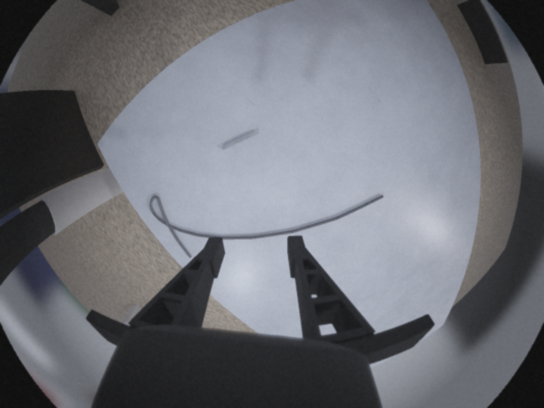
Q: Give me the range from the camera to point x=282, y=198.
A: About 200 mm
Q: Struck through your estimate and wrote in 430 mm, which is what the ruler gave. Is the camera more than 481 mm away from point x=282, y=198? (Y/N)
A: N
